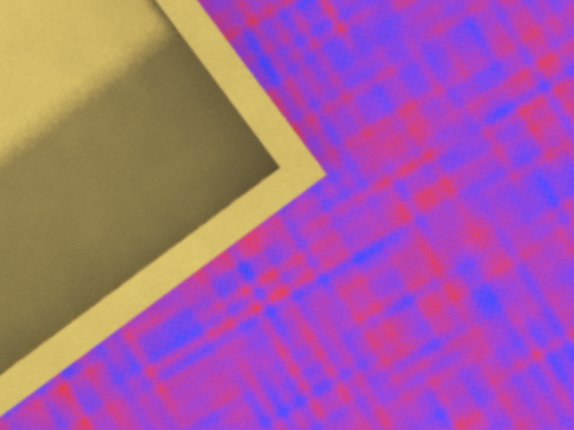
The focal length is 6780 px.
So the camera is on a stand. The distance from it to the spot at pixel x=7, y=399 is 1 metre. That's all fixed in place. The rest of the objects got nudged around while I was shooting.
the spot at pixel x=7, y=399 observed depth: 1 metre
